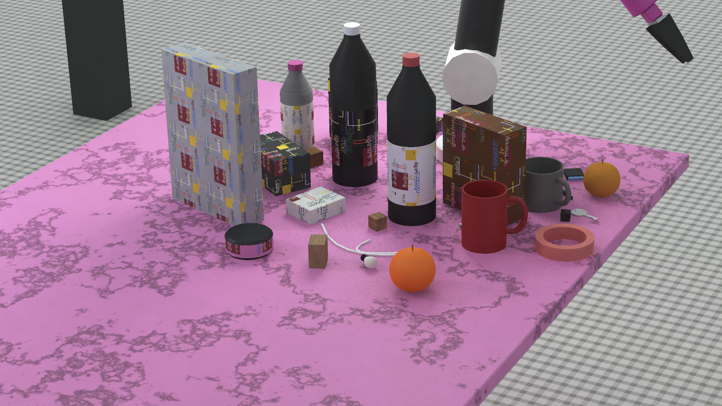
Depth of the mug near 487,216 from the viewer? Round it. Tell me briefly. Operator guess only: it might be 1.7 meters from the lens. Around 2.7 meters.
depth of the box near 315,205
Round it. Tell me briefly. Roughly 2.9 meters.
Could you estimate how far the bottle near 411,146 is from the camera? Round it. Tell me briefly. Looks like 2.8 meters.
